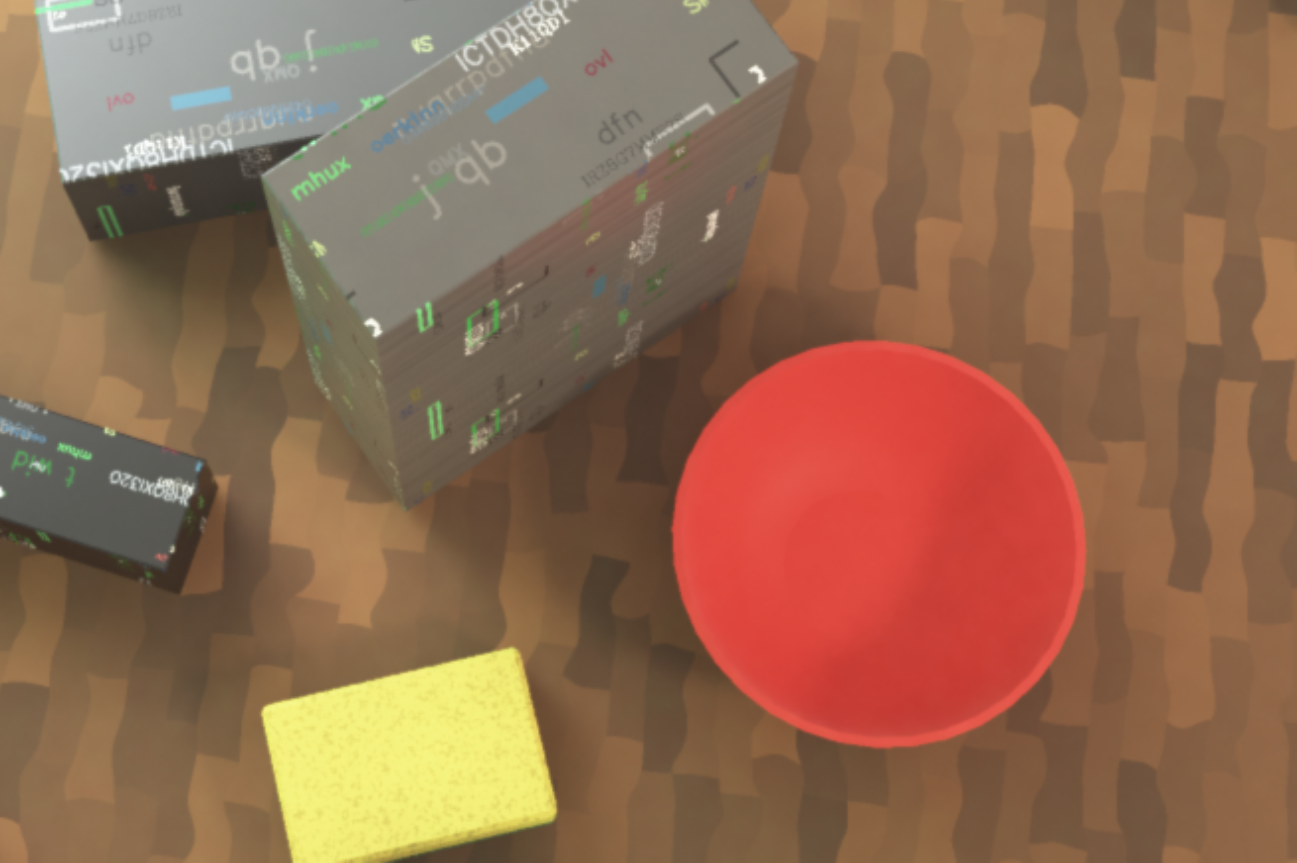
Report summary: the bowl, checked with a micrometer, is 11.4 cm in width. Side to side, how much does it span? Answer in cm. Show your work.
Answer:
Physical size = 11.4 cm (from the question)
So the width is 11.4 cm.
